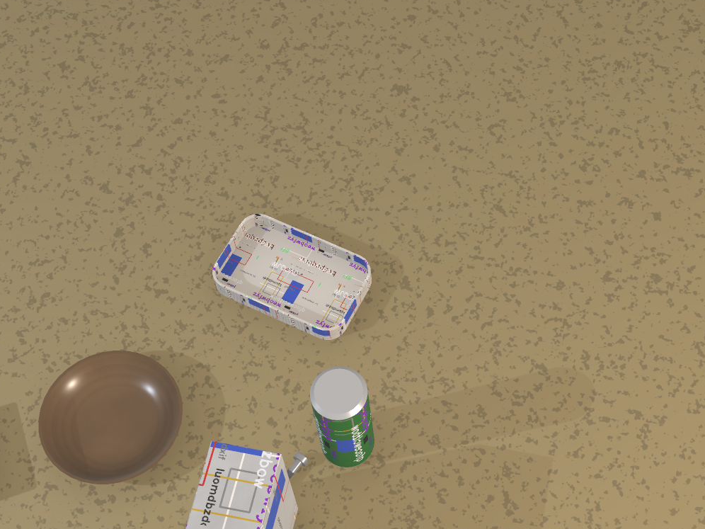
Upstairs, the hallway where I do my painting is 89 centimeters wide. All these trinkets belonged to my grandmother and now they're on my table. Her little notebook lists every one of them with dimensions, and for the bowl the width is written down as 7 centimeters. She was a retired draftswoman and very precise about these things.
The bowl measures 7 centimeters across.
